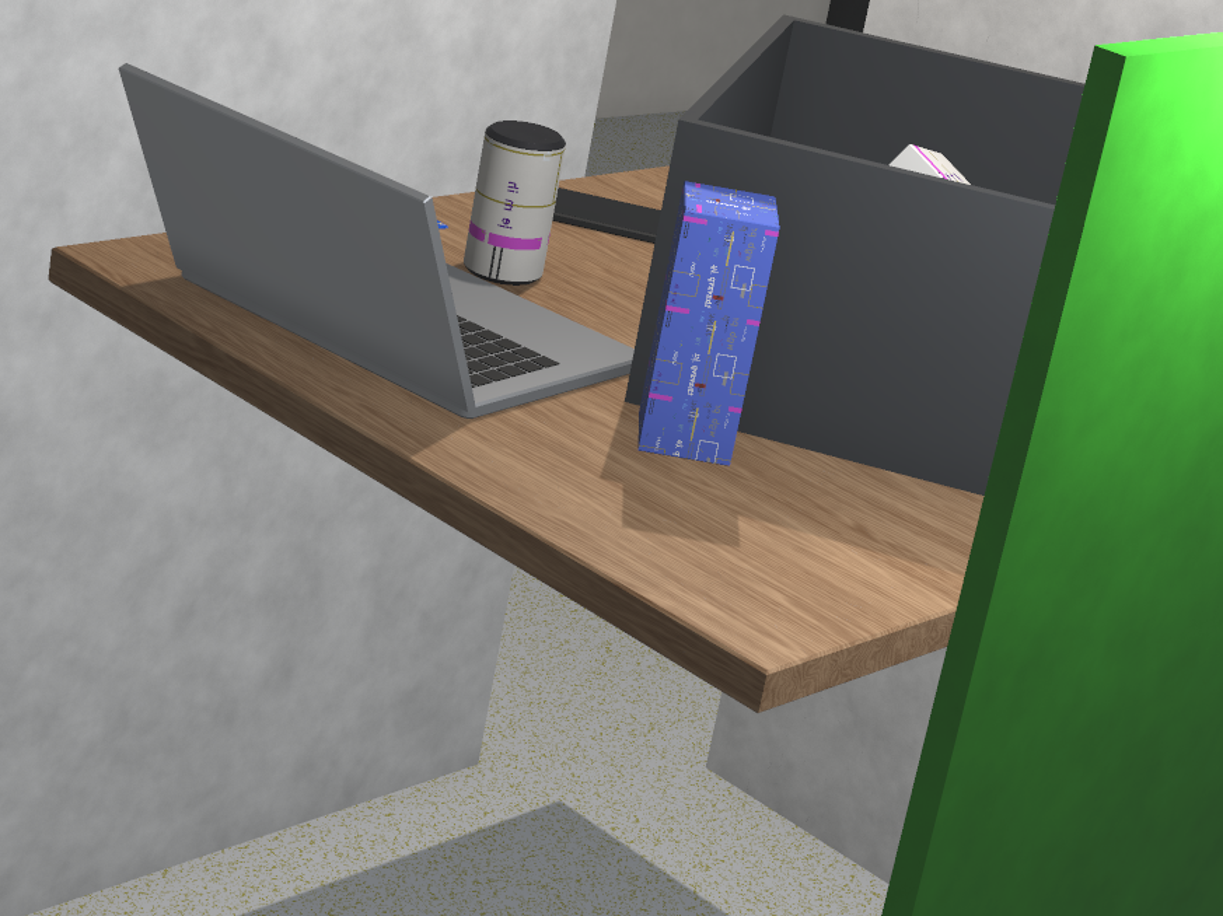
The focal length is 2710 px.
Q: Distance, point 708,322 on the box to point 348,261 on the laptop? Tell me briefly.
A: About 0.26 metres.
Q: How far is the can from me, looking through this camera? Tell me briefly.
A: 2.18 metres.
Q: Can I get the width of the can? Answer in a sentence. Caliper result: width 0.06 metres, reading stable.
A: It's 0.06 metres.
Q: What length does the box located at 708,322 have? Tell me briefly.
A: 0.18 metres.
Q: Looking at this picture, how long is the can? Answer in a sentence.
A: It's 0.12 metres long.
